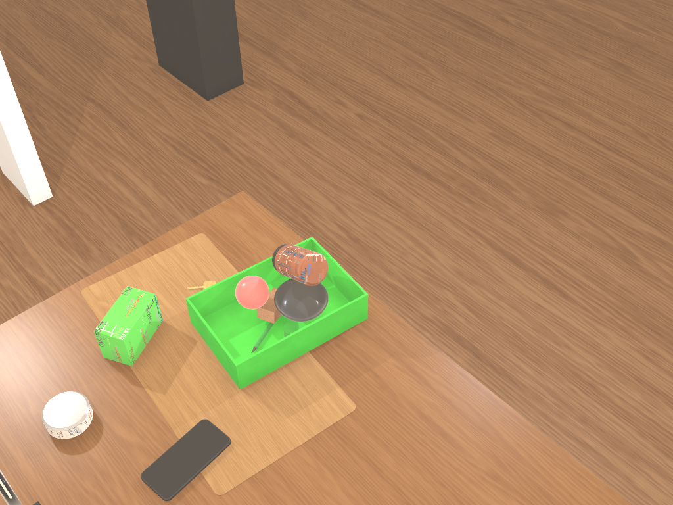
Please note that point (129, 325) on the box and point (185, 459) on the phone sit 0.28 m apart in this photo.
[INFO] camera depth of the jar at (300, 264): 1.47 m.
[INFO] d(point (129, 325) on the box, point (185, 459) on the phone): 0.28 m.
